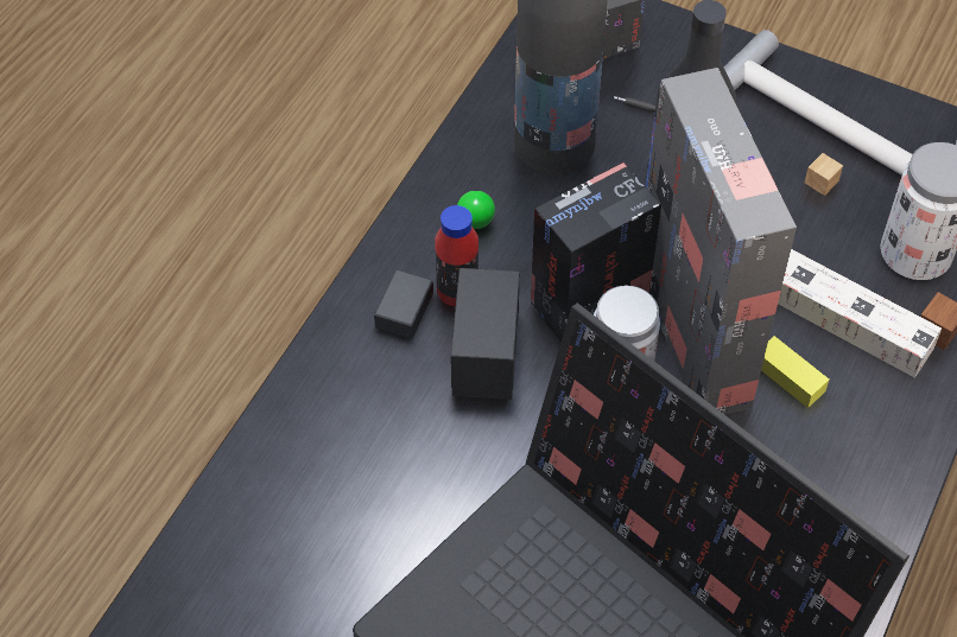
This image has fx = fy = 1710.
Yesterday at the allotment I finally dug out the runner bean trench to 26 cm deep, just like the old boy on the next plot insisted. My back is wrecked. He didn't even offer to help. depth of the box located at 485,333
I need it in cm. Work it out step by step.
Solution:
Physical span ≈ 12.3 cm
Endpoints: (480, 396), (489, 270)
Span in the image = √((489 - 480)² + (396 - 270)²) = 126 px
Distance from the camera = focal length × physical span / span in the image = 1710 × 12.3 / 126 = 166.9 cm
